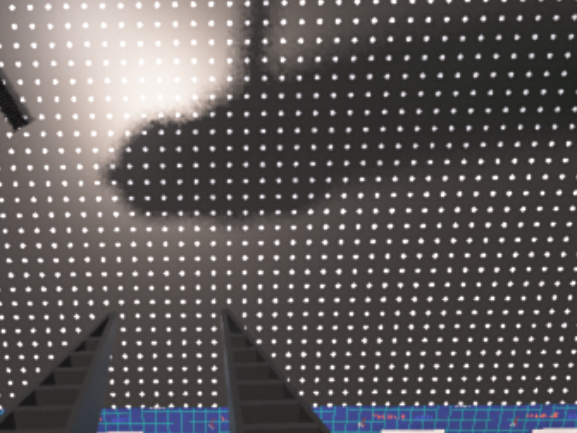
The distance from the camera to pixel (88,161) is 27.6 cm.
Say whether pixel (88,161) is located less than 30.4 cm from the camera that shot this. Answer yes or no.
yes

